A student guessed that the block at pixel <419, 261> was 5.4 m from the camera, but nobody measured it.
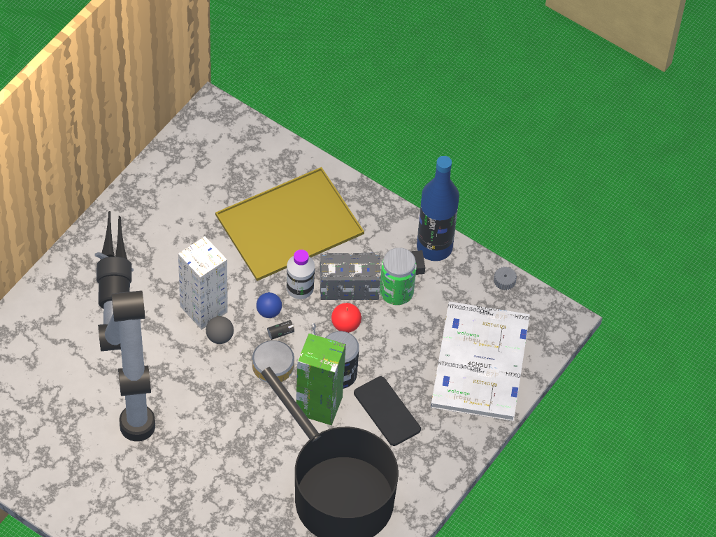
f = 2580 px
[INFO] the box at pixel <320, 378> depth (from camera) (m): 5
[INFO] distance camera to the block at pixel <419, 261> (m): 5.3
